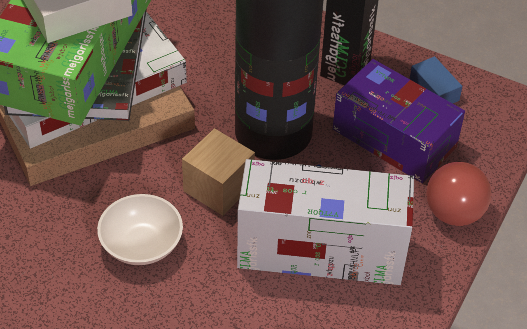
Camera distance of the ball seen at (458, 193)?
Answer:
1197 millimetres
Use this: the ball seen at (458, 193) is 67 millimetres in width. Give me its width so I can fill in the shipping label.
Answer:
67 millimetres
